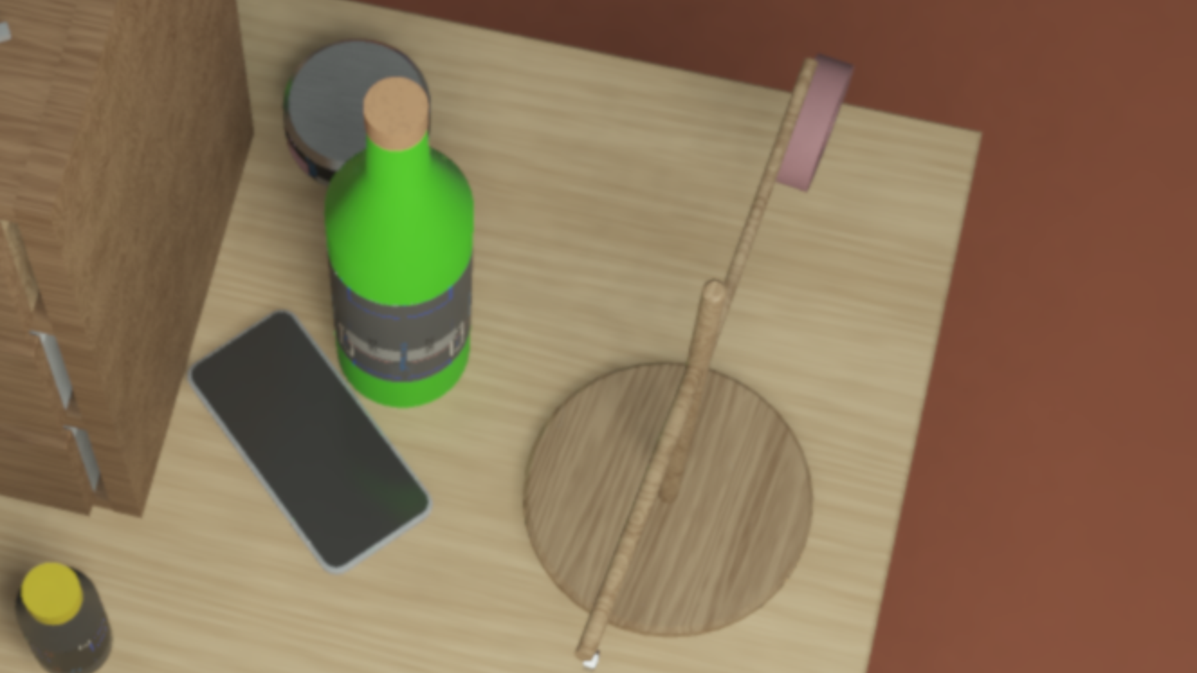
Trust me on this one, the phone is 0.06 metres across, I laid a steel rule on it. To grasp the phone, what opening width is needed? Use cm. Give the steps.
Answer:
Real span ≈ 6.0 cm (given)
Answer: 6.0 cm
